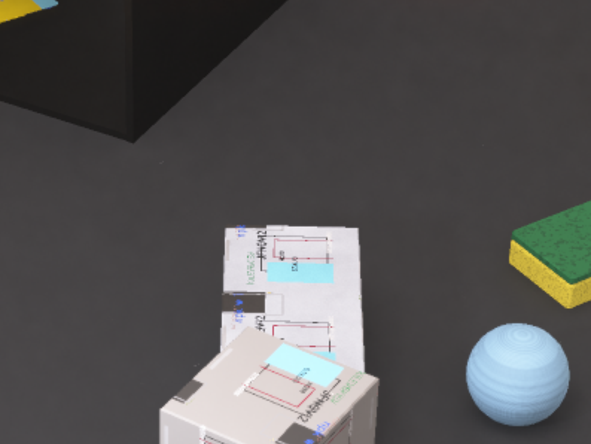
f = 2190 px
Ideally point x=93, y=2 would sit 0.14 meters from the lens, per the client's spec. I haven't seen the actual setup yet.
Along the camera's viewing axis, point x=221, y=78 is 1.53 meters out.
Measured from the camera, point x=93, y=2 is 1.6 meters away.
